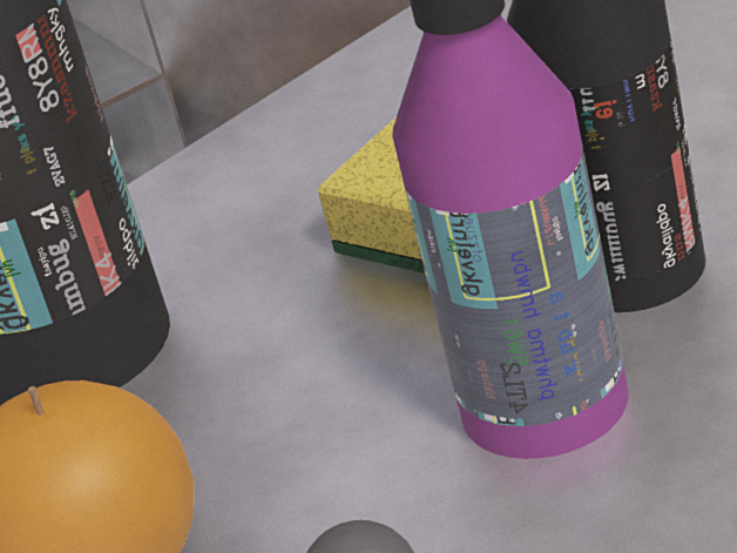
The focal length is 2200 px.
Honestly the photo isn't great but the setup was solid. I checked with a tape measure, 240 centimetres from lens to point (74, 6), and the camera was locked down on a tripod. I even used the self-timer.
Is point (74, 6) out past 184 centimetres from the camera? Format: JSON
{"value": true}

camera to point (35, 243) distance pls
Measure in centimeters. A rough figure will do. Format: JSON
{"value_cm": 84}

